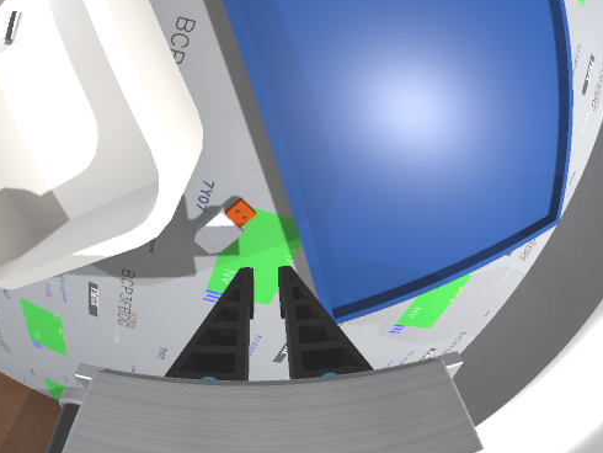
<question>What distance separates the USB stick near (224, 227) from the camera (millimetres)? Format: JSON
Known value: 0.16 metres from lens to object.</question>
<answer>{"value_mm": 160}</answer>
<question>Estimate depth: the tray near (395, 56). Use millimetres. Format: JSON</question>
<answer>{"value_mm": 132}</answer>
